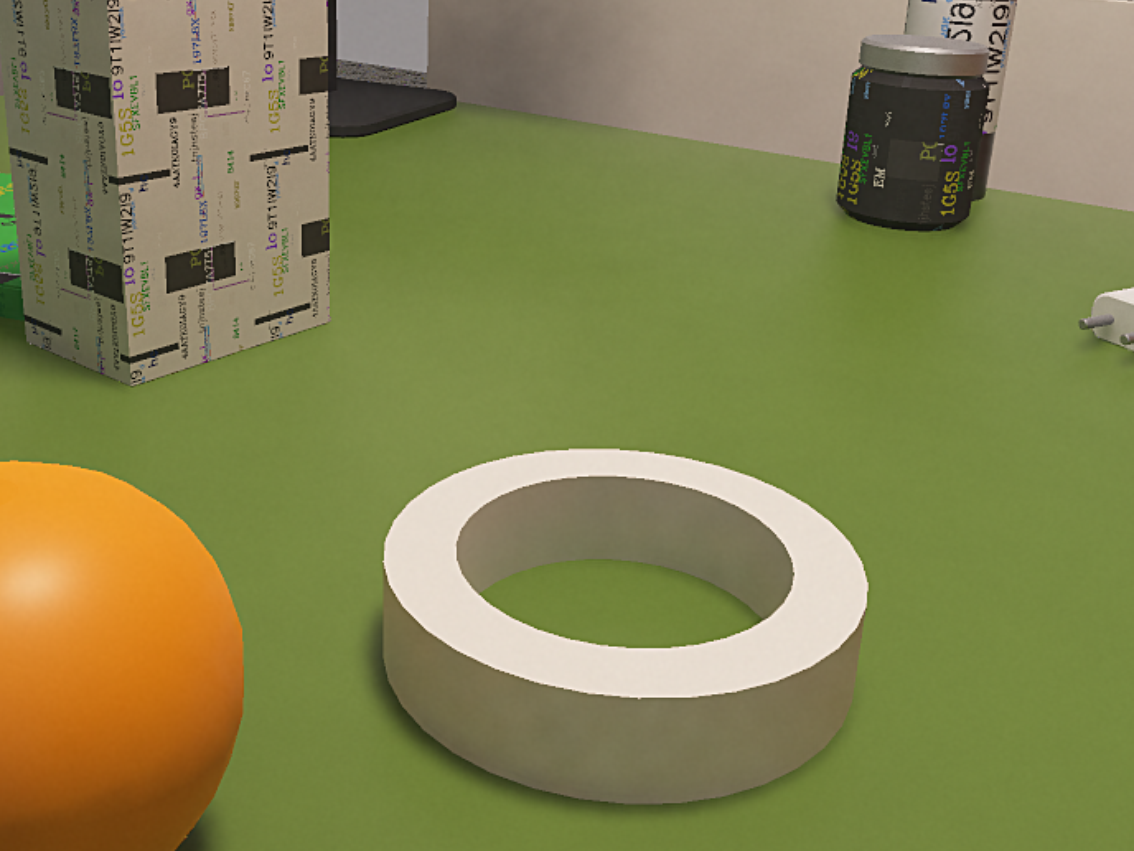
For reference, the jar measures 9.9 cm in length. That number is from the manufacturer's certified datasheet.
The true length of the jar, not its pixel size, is 9.9 cm.
